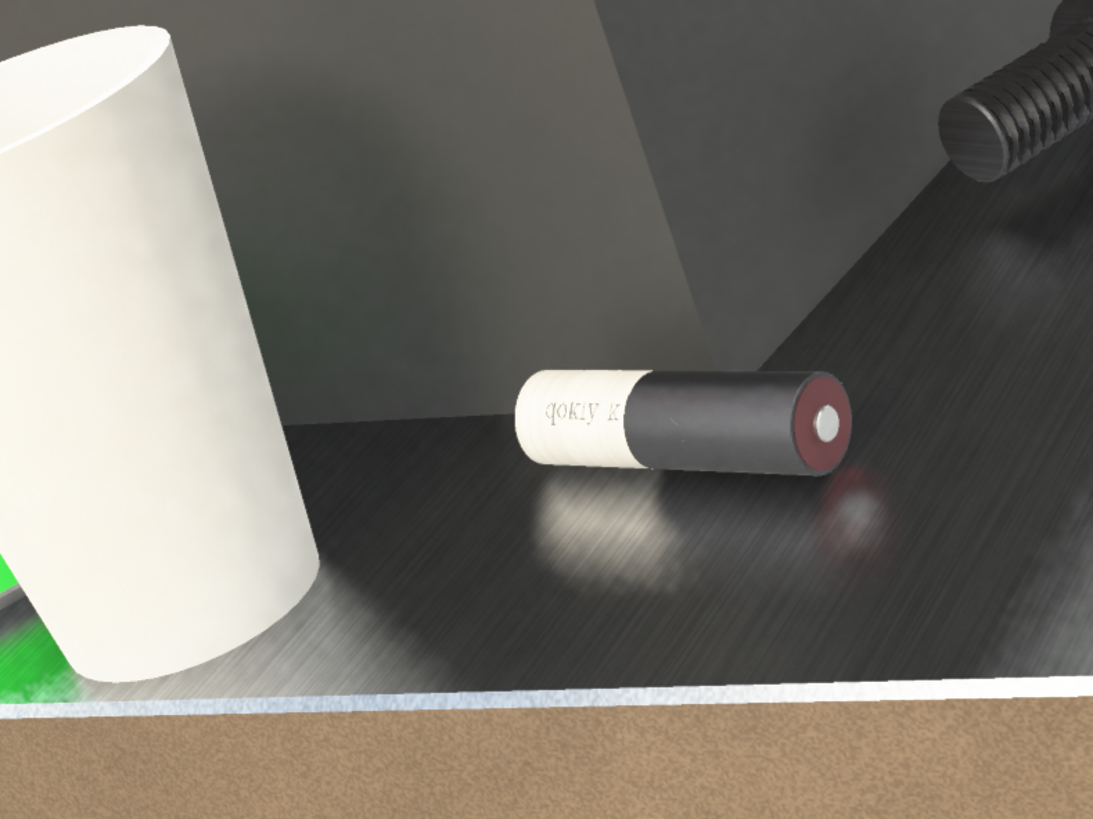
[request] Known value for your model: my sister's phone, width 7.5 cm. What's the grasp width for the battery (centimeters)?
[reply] 1.8 cm.
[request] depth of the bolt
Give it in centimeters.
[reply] 51 cm.
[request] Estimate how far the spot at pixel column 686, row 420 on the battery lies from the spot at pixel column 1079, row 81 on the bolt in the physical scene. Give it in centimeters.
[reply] 13.3 cm.
